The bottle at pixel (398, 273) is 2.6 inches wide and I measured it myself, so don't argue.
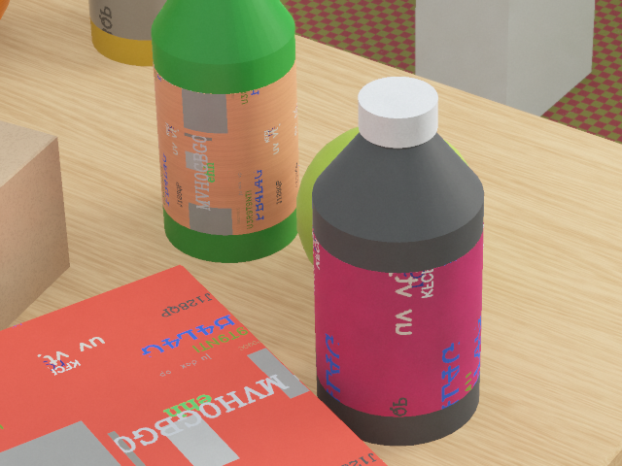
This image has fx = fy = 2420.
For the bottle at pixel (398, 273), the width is 2.6 inches.
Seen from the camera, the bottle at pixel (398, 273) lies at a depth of 36.3 inches.
